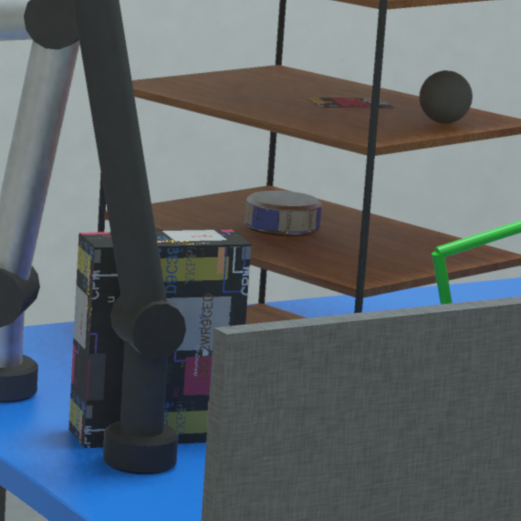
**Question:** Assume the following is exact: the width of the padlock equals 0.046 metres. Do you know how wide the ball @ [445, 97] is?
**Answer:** roughly 0.06 metres

